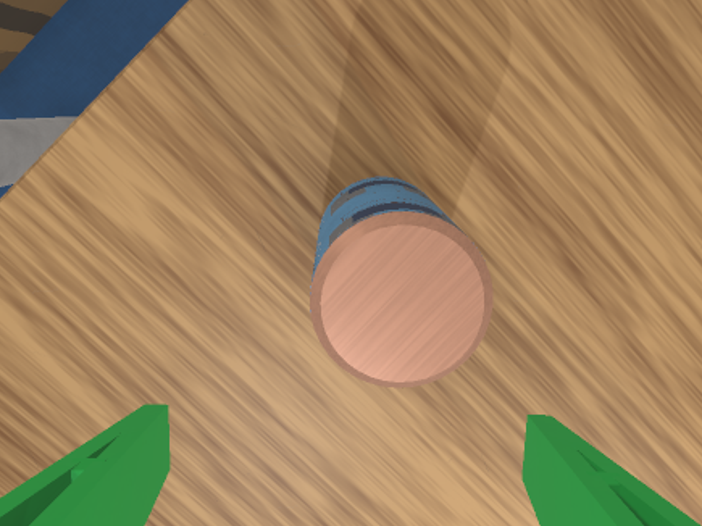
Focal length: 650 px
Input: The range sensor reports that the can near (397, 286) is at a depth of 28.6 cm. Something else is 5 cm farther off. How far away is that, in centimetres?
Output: 33.6 cm
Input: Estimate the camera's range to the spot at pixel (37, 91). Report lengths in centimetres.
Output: 144.5 cm
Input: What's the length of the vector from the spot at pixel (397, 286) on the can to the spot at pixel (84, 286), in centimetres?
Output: 25.3 cm
